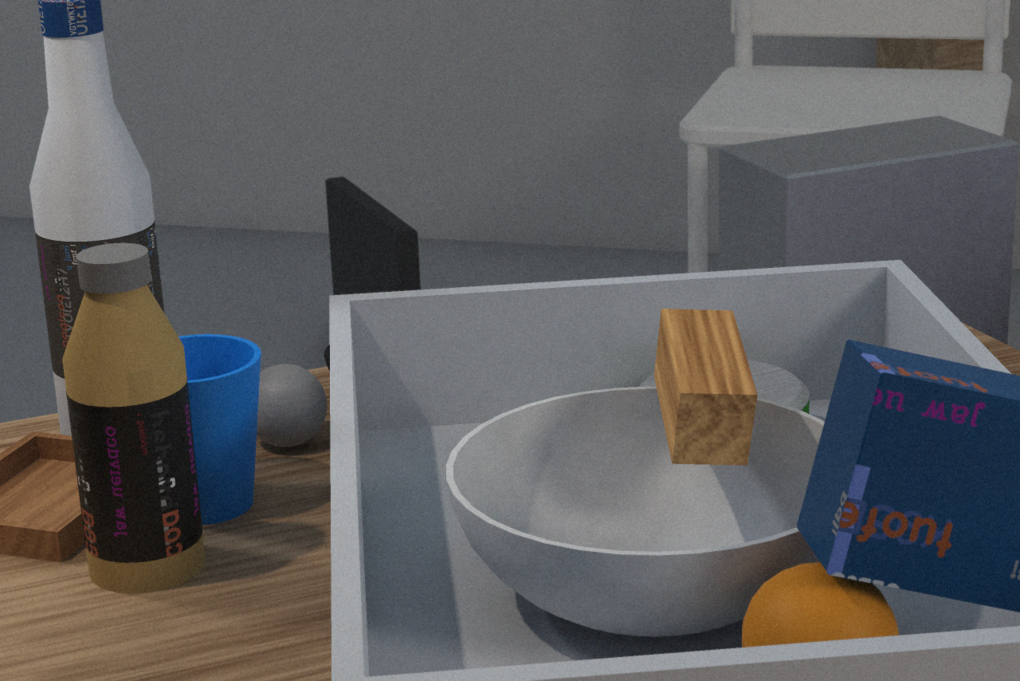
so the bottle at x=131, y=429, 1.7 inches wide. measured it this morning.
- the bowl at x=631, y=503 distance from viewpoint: 28.4 inches
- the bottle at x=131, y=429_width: 1.7 inches
